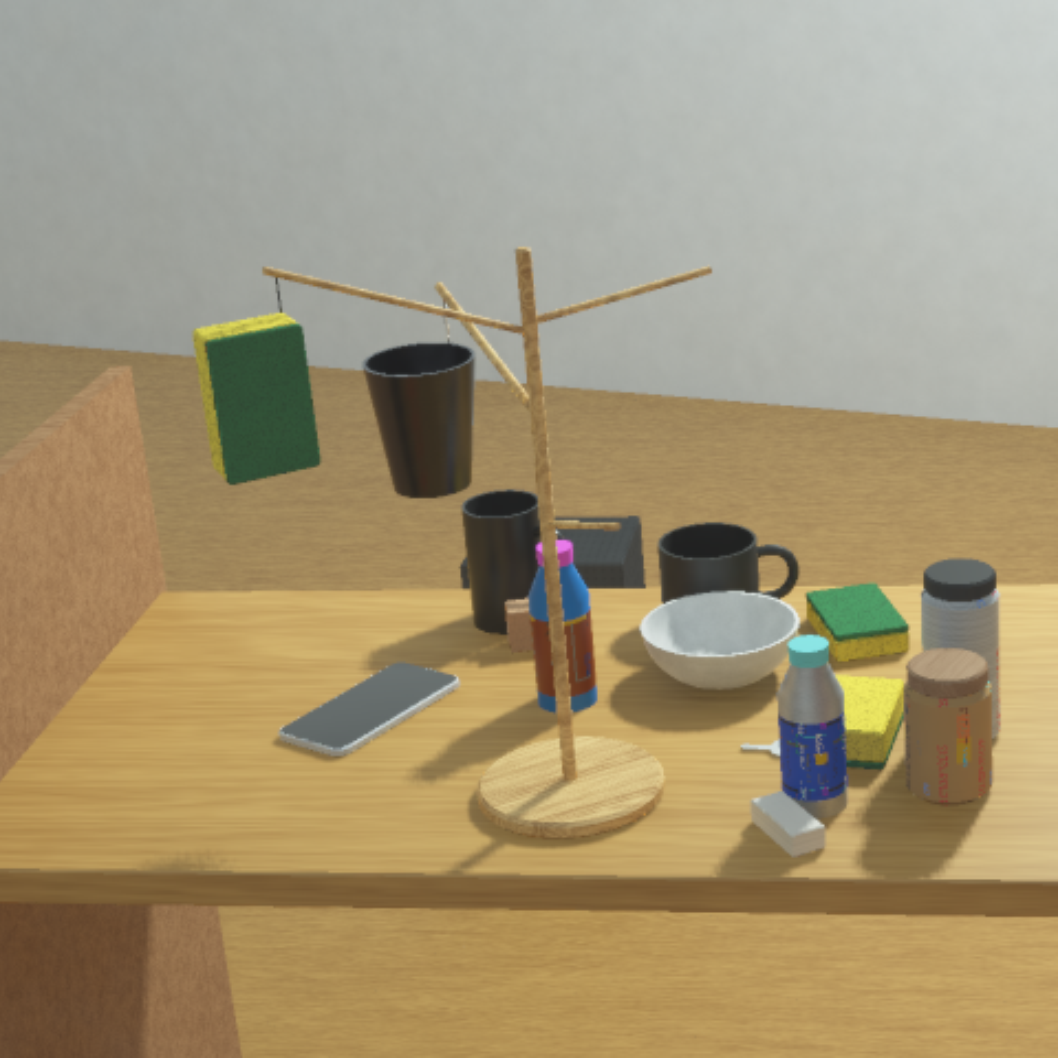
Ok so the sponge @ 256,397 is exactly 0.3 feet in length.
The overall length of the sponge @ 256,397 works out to 0.3 feet.
